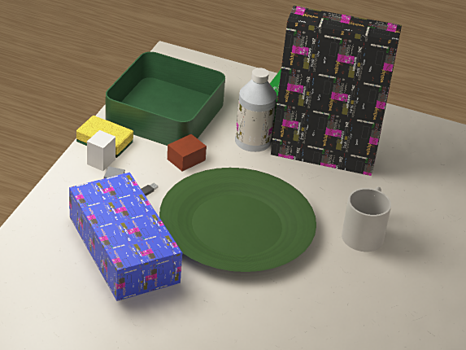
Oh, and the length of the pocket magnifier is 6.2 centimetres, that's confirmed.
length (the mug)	11 centimetres
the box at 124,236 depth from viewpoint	181 centimetres
